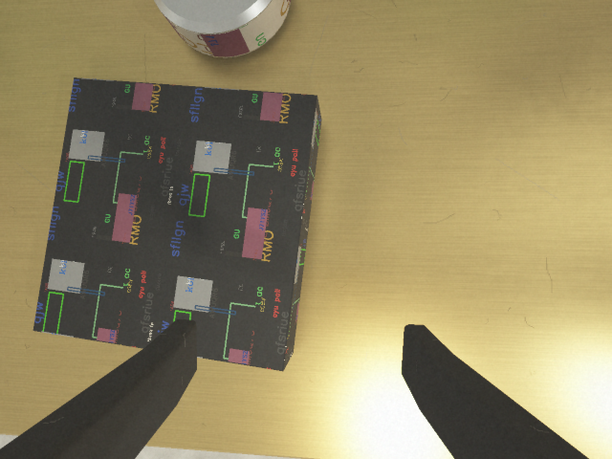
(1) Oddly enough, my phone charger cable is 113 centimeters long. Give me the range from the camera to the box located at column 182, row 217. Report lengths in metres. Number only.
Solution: 0.204
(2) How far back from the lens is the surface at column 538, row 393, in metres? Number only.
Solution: 0.213
